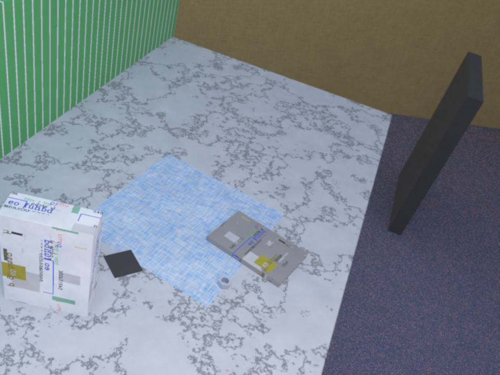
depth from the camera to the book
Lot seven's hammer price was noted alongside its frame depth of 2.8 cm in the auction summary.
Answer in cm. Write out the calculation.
True size ≈ 19.5 cm
Edges: (222, 224), (293, 270)
Apparent size = √((293 - 222)² + (270 - 224)²) = 85 px
Focal length ≈ 520 px
Depth = focal length · true size / apparent size = 520 · 19.5 / 85 = 119.3 cm
